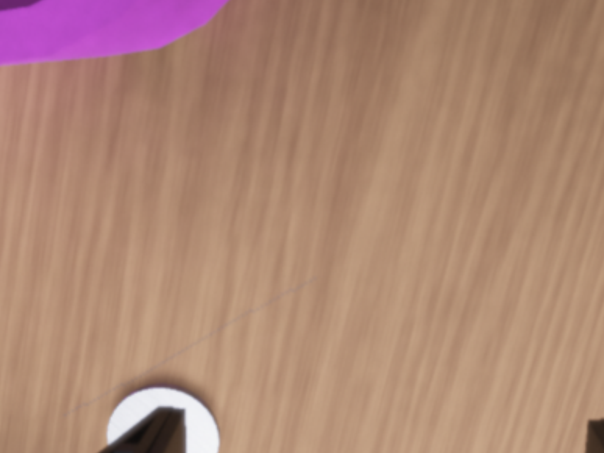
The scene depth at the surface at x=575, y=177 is 0.126 metres.
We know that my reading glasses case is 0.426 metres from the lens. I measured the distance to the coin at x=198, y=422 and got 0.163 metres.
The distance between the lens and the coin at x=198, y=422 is 0.163 metres.
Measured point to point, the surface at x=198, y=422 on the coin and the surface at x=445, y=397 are 0.06 metres apart.
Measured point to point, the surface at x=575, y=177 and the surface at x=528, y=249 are 0.02 metres apart.
